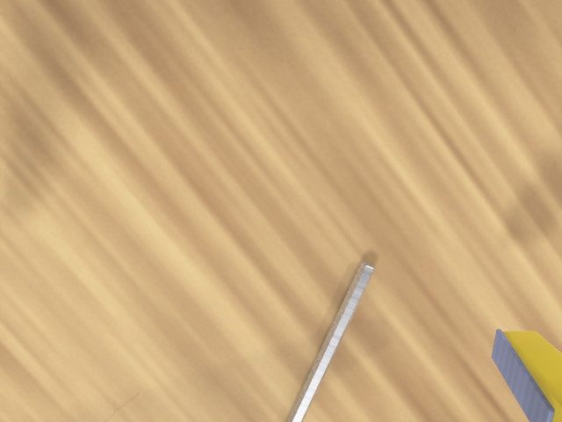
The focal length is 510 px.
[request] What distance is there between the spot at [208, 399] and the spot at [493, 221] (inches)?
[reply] 2.7
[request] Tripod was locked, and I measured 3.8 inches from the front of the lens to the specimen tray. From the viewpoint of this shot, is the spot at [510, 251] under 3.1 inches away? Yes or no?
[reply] no
